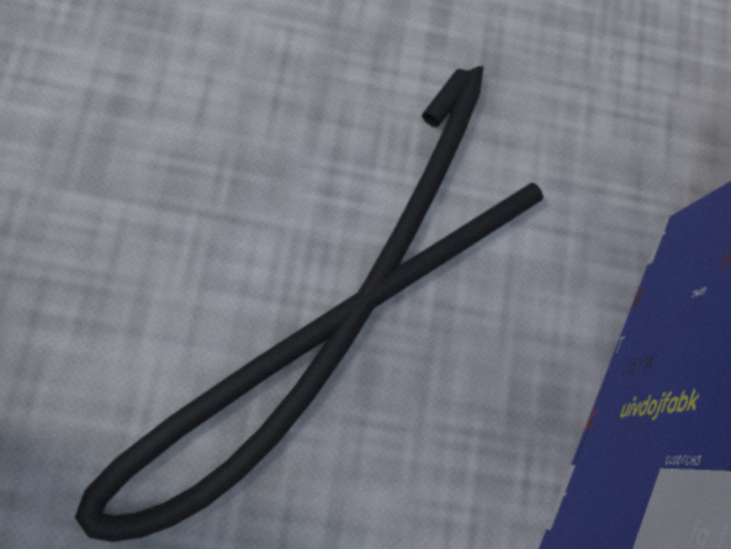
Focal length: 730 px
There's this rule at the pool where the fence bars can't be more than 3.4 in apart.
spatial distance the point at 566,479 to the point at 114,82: 6.7 in
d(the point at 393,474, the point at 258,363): 1.8 in
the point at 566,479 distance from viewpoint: 7.8 in
